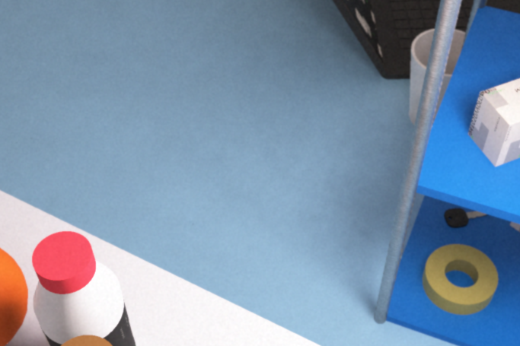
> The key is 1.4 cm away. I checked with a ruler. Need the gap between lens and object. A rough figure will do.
About 81 cm, going by the photo. Is 1.4 cm a typo?
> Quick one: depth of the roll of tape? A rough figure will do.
73 cm
